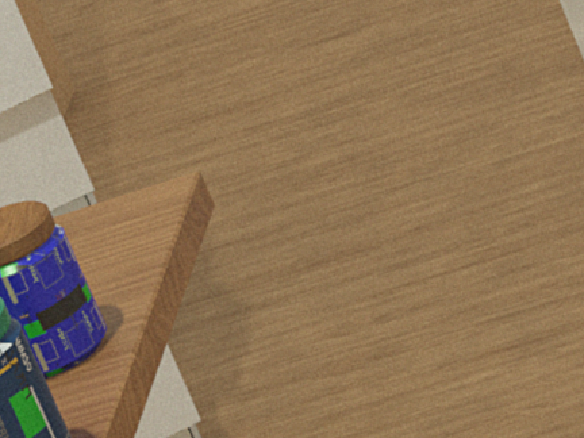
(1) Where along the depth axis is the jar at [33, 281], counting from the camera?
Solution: approximately 12.8 feet
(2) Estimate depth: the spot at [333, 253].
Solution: approximately 20.2 feet
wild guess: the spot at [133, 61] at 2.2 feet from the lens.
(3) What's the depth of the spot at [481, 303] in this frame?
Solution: approximately 19.3 feet
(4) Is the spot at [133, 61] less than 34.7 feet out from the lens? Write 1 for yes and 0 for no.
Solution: 1
